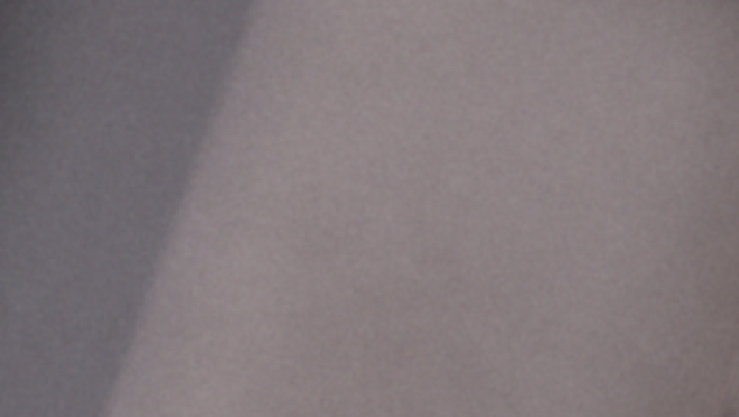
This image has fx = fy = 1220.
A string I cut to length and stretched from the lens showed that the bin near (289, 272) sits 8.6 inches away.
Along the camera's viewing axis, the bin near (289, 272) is 8.6 inches out.
